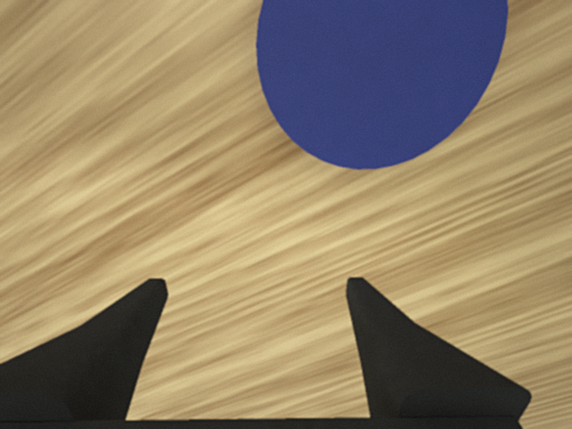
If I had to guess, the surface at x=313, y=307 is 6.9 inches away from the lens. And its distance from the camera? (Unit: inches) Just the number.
8.1
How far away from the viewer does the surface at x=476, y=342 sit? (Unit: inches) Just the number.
8.6
